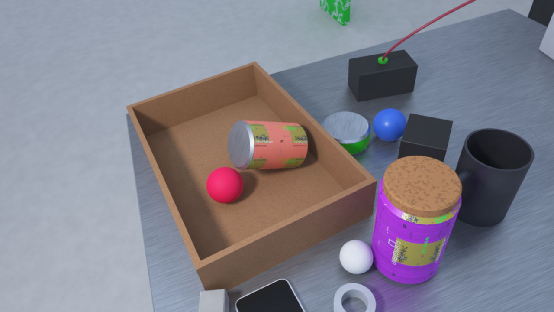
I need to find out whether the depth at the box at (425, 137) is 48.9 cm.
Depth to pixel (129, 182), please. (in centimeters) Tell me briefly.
It's 155.2 cm away.
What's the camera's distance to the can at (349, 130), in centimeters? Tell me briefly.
About 67.2 cm from the camera.
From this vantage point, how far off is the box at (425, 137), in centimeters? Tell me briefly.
58.7 cm or so.
